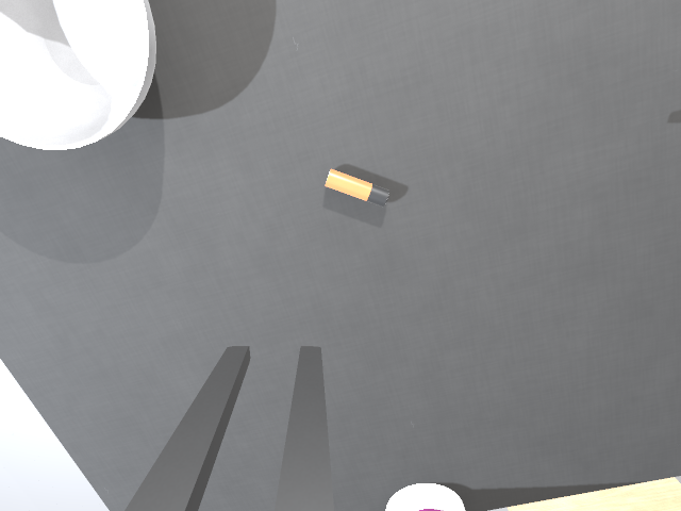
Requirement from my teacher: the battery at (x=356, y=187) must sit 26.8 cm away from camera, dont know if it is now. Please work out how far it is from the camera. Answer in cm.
About 27.7 cm.

